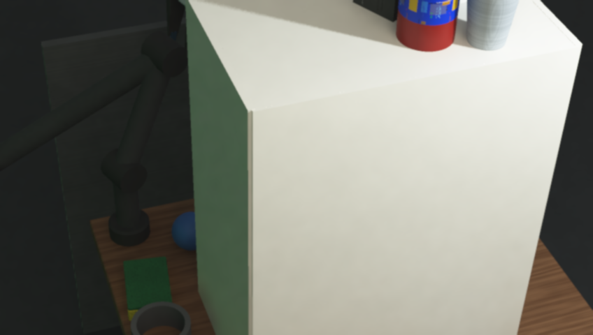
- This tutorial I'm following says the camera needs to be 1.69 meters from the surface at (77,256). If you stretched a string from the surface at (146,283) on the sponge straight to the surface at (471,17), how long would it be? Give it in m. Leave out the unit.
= 0.75
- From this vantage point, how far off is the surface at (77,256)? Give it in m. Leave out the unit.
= 2.49
